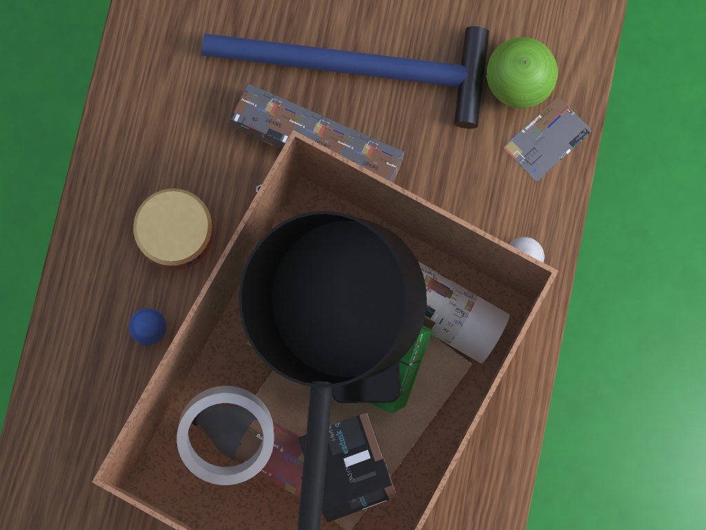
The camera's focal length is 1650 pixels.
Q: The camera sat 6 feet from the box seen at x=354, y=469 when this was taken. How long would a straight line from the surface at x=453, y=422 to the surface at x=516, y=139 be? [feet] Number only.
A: 1.2
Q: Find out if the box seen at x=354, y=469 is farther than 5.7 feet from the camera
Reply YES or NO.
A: YES
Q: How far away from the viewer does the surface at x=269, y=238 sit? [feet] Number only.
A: 6
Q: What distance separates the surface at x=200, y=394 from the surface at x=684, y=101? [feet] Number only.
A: 5
